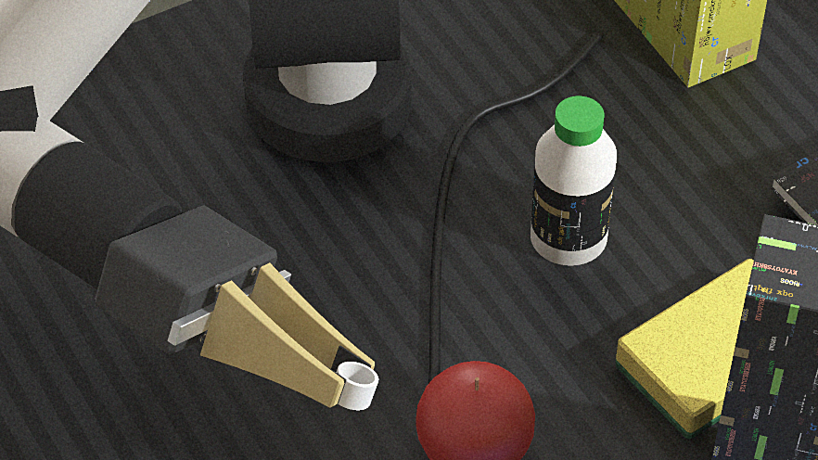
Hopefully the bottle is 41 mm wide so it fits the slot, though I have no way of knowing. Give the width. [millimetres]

50 mm or so.

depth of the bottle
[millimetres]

About 1269 mm.

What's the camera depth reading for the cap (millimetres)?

Depth: 1109 mm.

